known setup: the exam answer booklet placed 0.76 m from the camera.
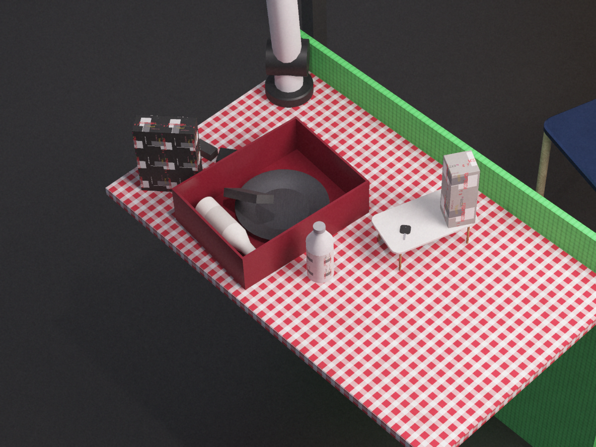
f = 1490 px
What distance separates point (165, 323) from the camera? ~4.77 m
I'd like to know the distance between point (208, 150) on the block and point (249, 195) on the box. ~0.28 m
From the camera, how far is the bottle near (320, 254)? ~3.61 m
